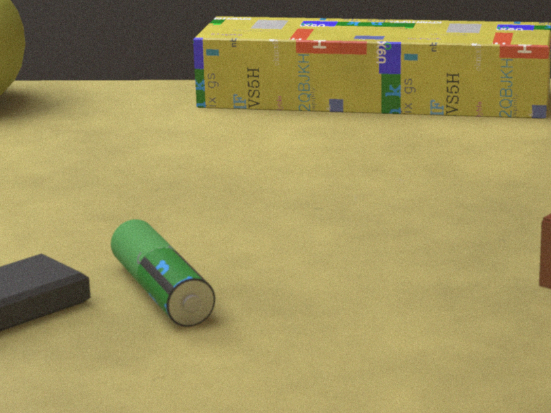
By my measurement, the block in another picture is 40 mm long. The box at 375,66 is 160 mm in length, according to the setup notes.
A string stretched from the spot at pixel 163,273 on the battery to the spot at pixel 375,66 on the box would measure 231 mm.
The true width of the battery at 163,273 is 16 mm.
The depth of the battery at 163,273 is 479 mm.
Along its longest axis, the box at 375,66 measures 160 mm.
